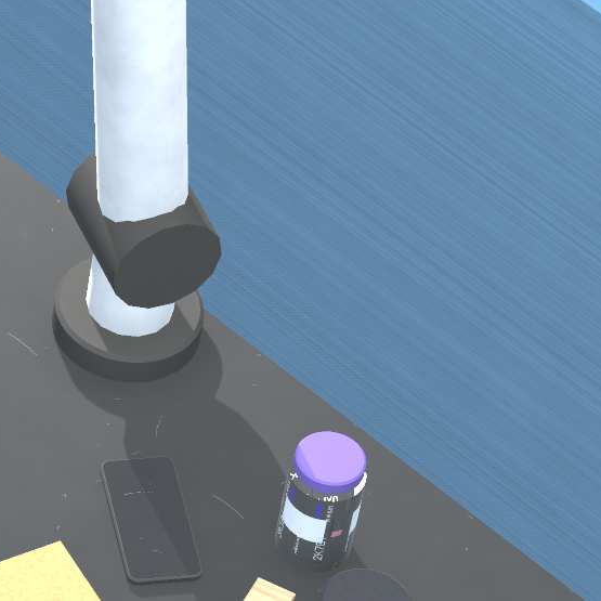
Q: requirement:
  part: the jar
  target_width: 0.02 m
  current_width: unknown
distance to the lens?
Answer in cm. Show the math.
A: Real size ~ 6.7 cm
Edges: (284, 493), (359, 510)
Size in pixels = sqrt((359 - 284)**2 + (510 - 493)**2) = 77 px
Focal length ~ 4770 px
Distance from the camera = focal length * real size / size in pixels = 4770 * 6.7 / 77 = 415.1 cm
